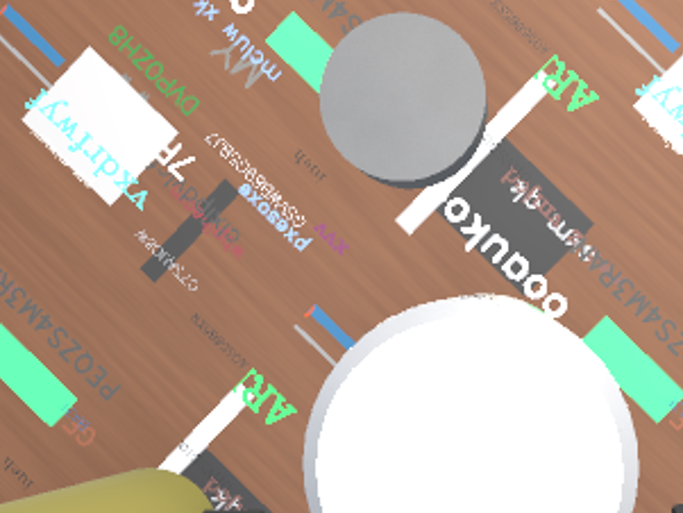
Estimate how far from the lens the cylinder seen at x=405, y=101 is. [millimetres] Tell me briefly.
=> Measured from the camera, the cylinder seen at x=405, y=101 is 258 millimetres away.
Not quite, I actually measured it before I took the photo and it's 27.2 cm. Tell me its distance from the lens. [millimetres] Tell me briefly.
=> Measured from the camera, the cylinder seen at x=405, y=101 is 272 millimetres away.
